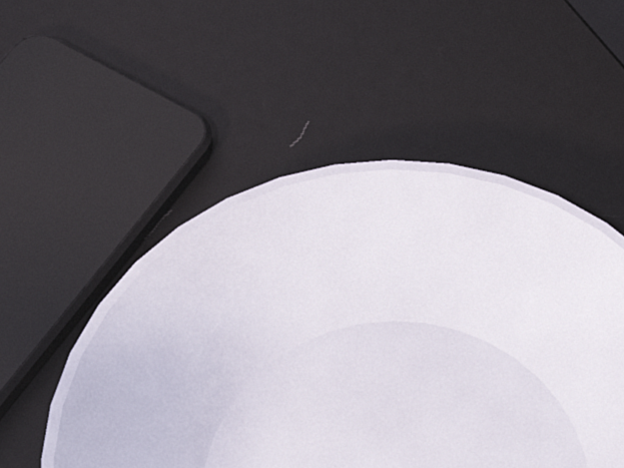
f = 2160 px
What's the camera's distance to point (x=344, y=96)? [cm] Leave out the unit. 62.7
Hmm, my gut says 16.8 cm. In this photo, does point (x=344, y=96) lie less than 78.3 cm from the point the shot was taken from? Yes.
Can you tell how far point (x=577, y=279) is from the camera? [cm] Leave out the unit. 57.3
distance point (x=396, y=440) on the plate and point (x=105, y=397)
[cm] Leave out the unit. 7.6
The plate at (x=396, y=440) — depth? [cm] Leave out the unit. 56.4
